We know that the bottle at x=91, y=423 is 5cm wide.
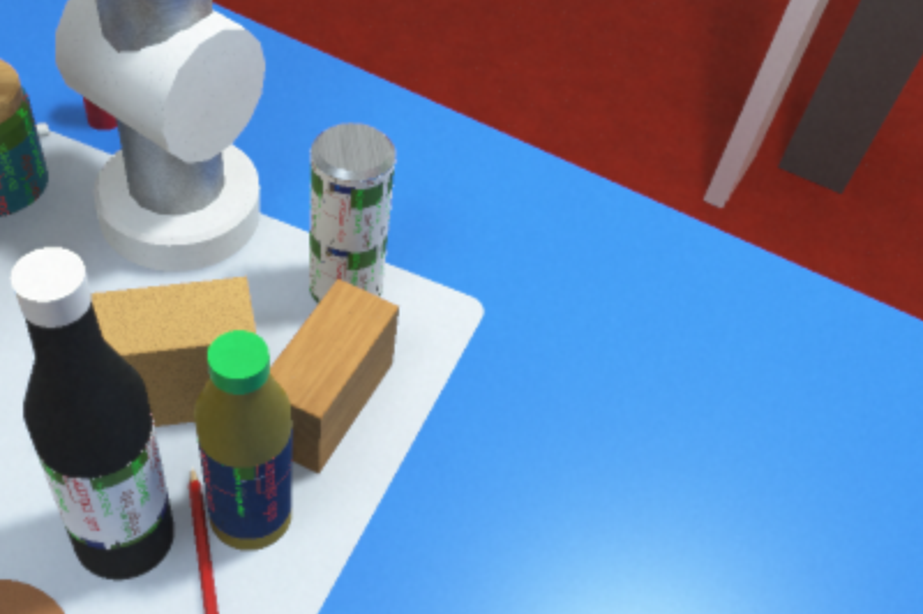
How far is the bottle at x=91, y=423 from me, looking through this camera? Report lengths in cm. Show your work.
True size = 5.0 cm (your figure)
Edge pixels: (28, 433), (147, 393)
Apparent size = √((147 - 28)² + (433 - 393)²) = 126 px
Focal length ≈ 1010 px
Distance from the camera = focal length · true size / apparent size = 1010 · 5.0 / 126 = 40.1 cm
